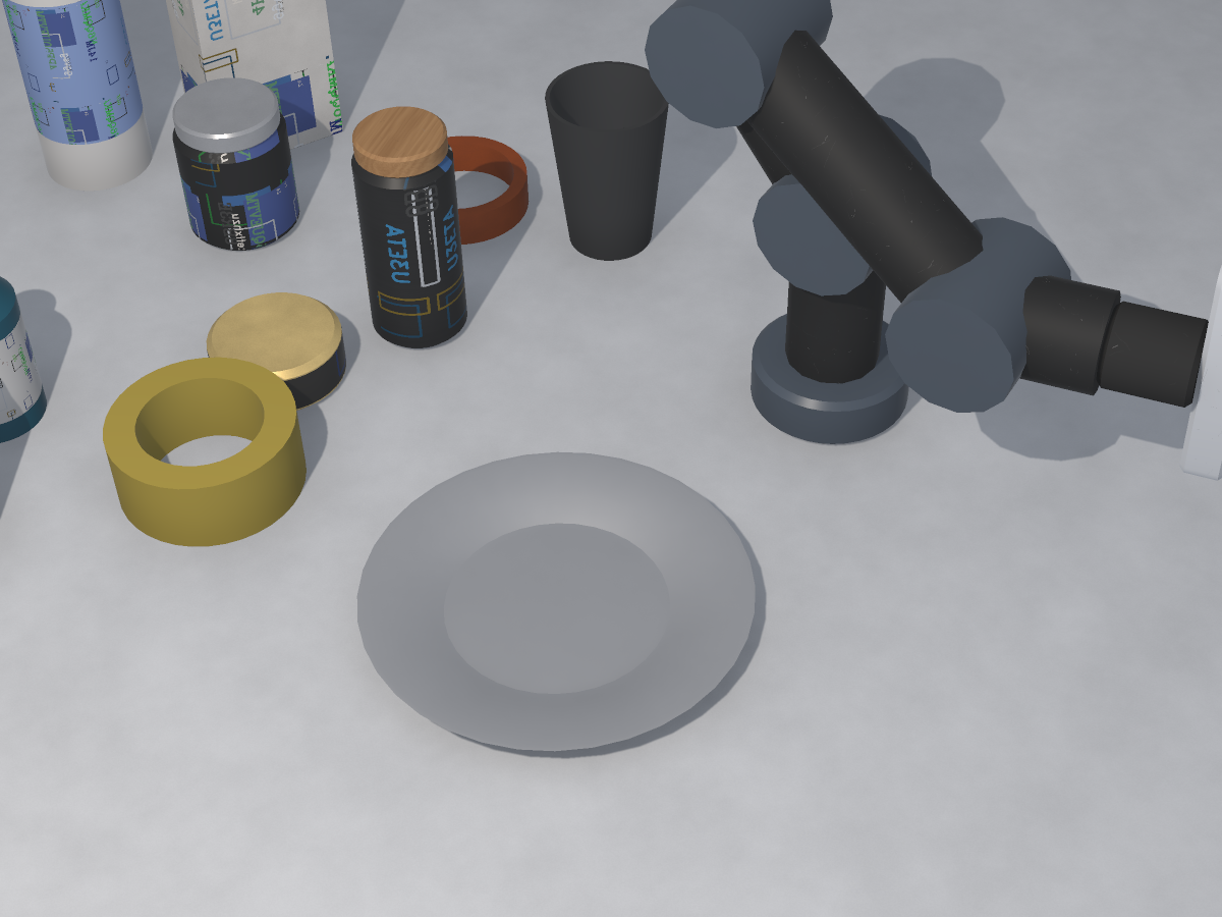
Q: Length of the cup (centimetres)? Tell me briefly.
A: Roughly 13 cm at its longest.
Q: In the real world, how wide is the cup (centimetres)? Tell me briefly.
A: Around 7 cm across.
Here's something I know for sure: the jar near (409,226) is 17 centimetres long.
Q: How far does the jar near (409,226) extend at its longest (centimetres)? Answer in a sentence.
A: You said it's 17 cm.
